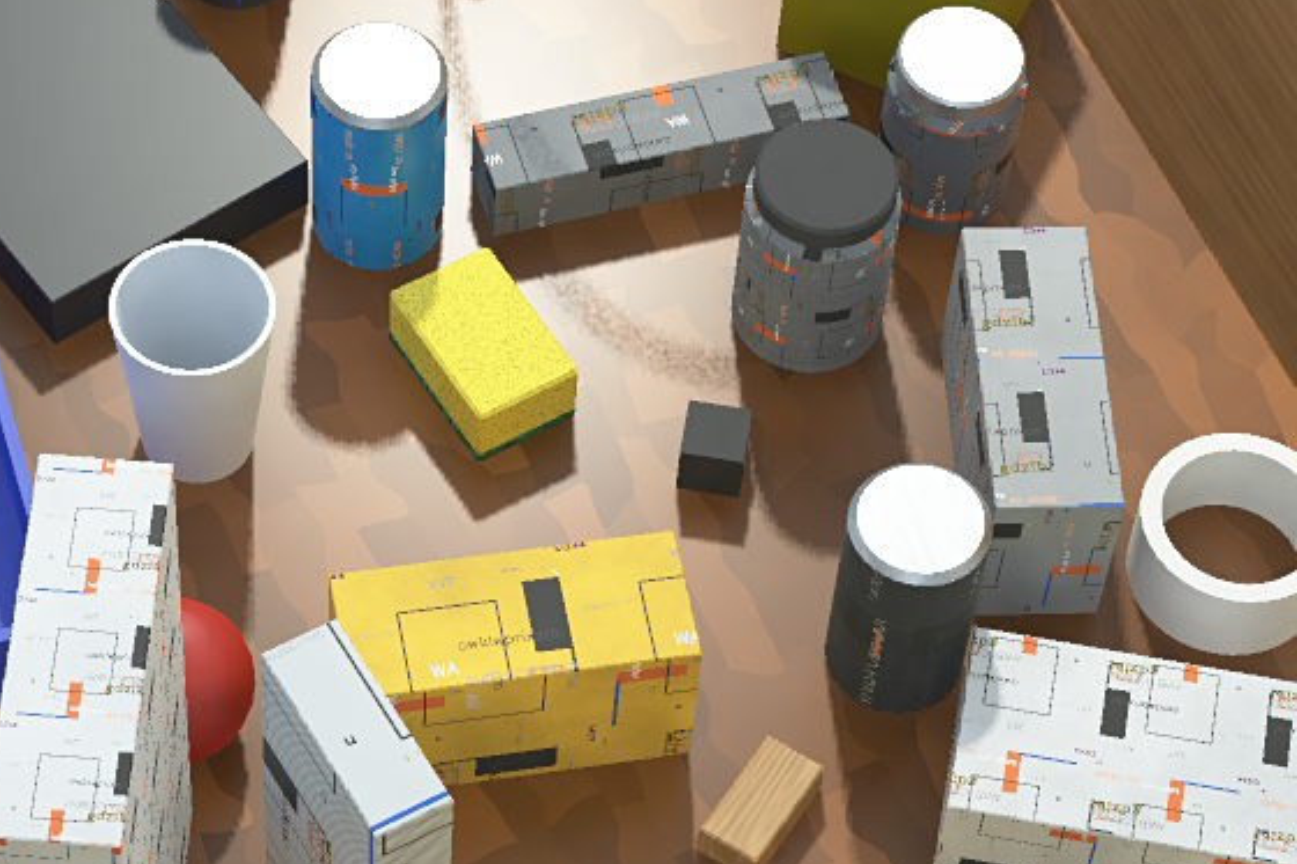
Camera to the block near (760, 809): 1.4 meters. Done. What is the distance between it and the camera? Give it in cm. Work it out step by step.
Depth: about 140.0 cm (from the question)
There's nothing to calculate: the depth is 140.0 cm.
